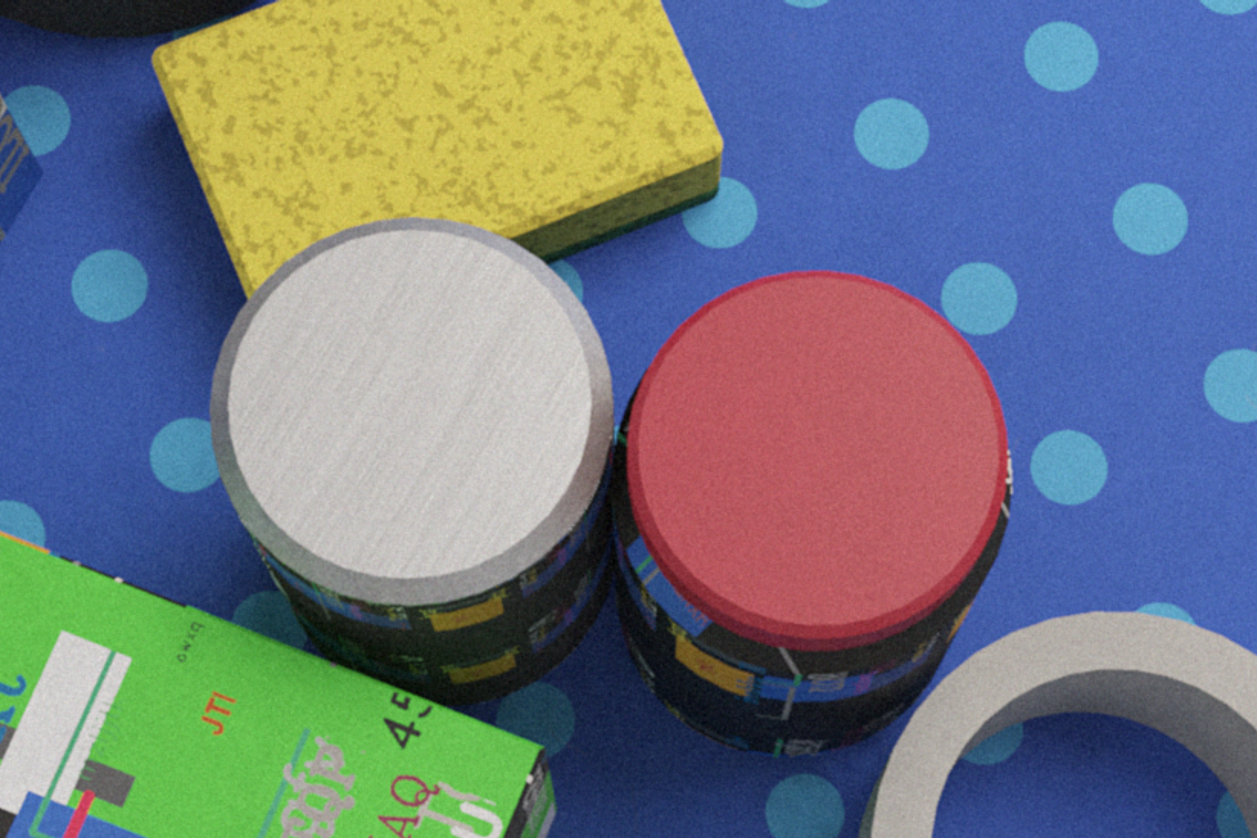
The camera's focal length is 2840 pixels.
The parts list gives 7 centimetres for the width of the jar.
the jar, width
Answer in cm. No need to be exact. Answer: 7
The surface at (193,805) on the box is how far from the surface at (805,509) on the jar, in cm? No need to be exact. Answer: 12
